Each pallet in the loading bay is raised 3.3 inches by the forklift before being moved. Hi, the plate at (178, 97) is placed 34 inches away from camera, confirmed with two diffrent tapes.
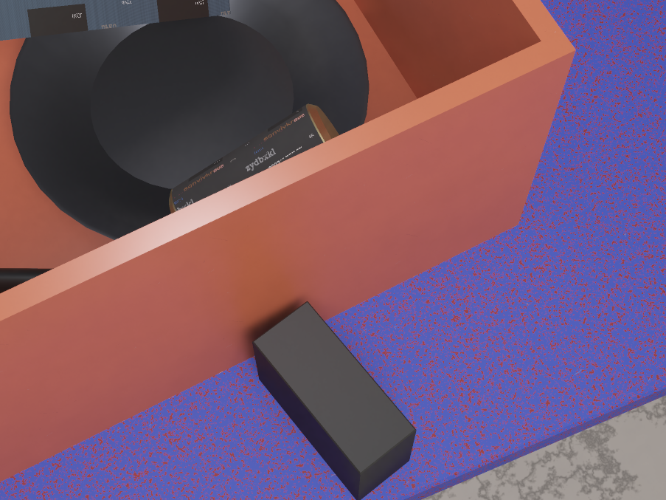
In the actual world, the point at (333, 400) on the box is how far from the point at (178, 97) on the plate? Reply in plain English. Taking depth into account, the point at (333, 400) on the box and the point at (178, 97) on the plate are 10.9 inches apart.
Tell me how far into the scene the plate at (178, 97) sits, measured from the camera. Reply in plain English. Seen from the camera, the plate at (178, 97) lies at a depth of 34 inches.
